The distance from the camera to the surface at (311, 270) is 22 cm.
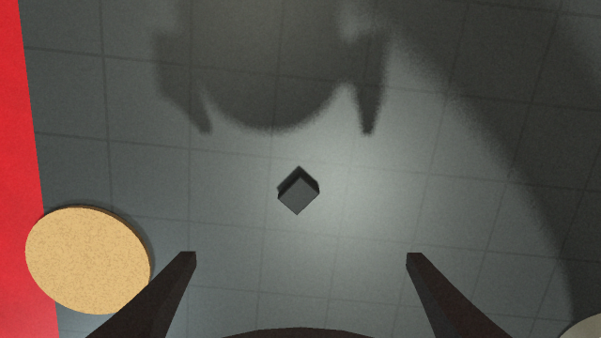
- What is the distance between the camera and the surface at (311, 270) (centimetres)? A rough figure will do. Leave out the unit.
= 22
